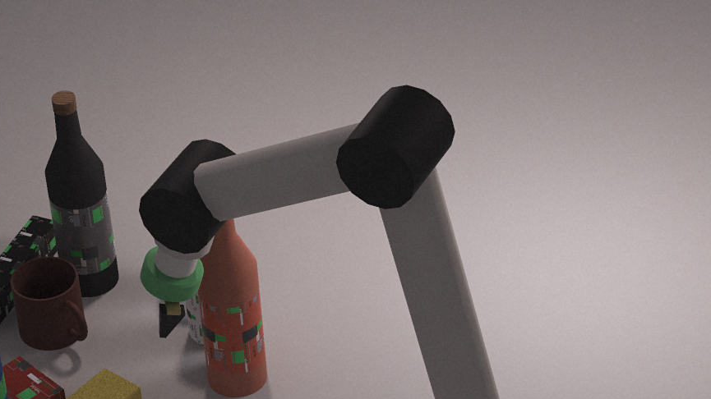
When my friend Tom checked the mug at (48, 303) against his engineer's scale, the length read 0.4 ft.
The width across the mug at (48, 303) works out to 0.3 ft.
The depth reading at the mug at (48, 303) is 10.3 ft.
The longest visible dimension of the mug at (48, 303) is 0.4 ft.
